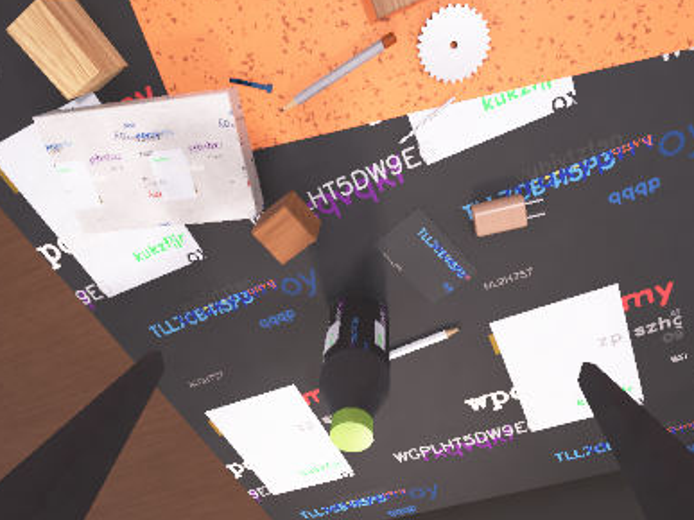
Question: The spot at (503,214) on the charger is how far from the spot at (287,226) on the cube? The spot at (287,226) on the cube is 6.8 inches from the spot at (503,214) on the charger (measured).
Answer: 6.8 inches

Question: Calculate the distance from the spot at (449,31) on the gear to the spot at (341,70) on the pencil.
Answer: 3.1 inches

